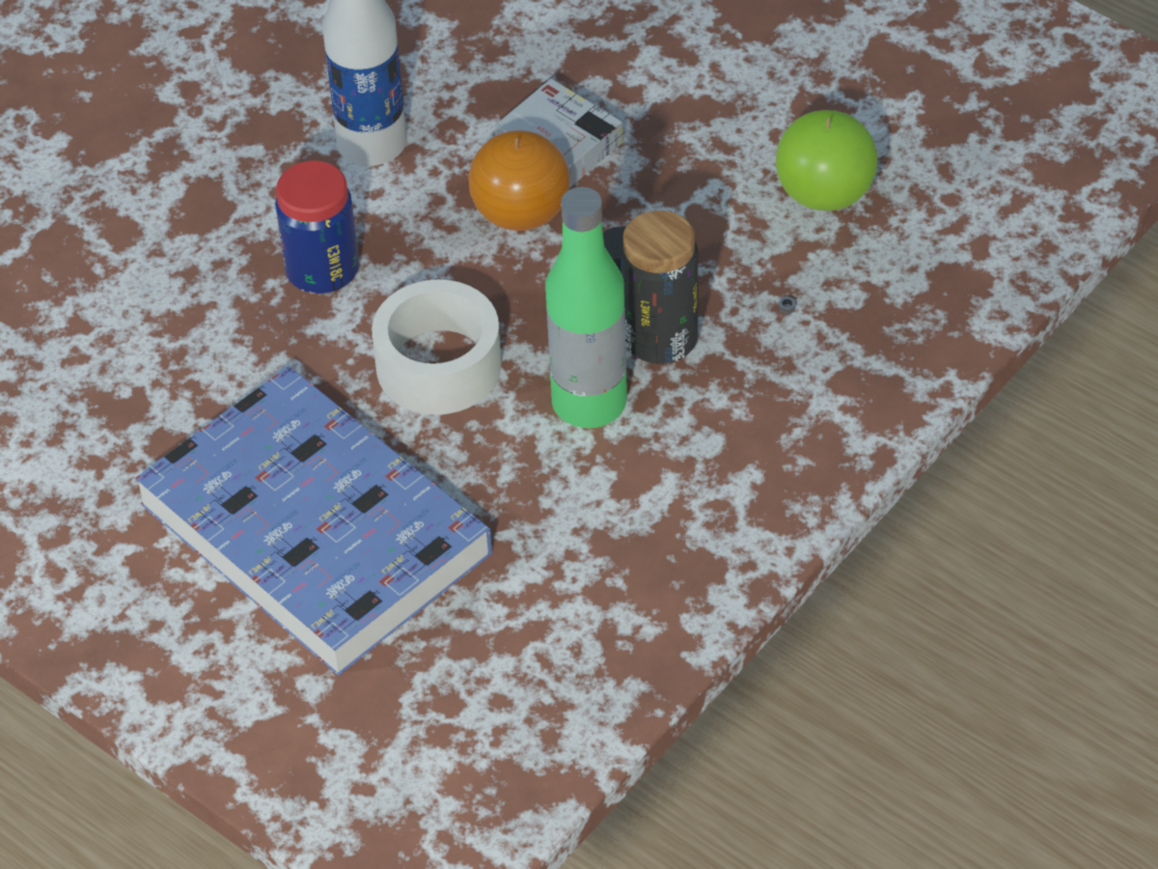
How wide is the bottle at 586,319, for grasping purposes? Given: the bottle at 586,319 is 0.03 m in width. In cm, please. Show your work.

Actual size ≈ 3.0 cm (as stated)
No estimate is needed, so the answer is 3.0 cm.
